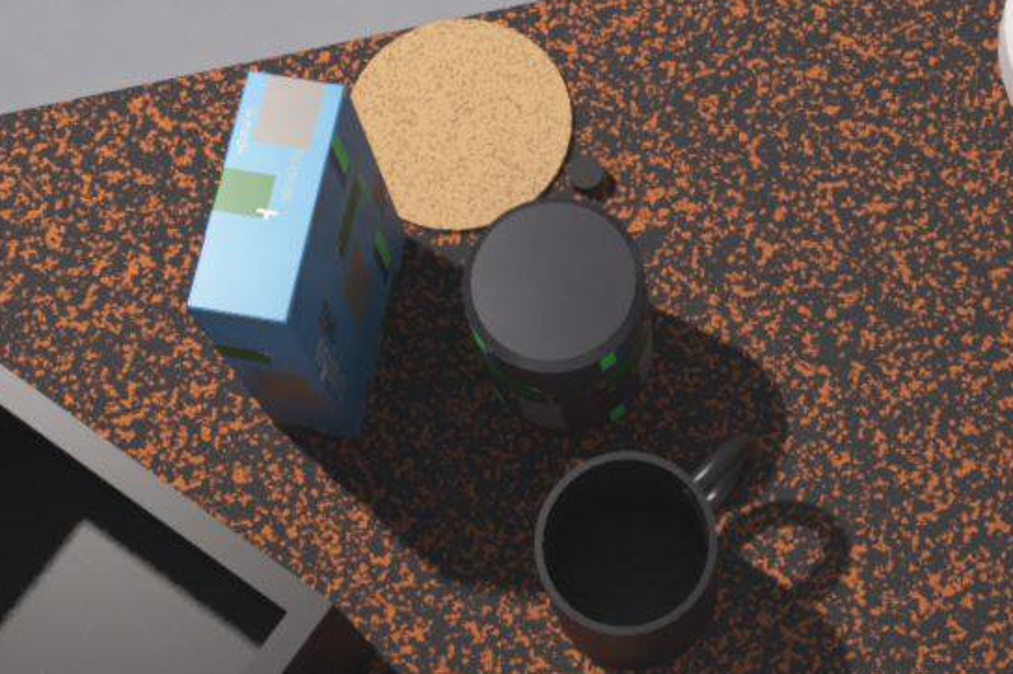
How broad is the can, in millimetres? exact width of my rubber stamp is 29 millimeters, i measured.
70 millimeters.
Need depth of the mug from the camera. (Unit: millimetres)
978 millimeters.
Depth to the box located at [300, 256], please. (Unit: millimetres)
842 millimeters.
